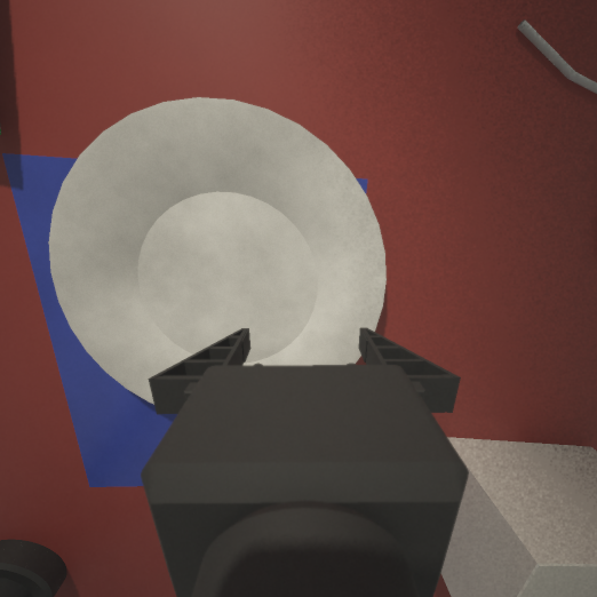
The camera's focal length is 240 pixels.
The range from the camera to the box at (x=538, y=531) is 16.4 cm.
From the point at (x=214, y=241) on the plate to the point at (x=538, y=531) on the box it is 30.1 cm.
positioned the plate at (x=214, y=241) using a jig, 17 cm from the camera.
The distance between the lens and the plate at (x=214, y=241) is 17 cm.
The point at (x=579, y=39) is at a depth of 14.2 cm.
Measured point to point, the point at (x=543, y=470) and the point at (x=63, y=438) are 42.3 cm apart.
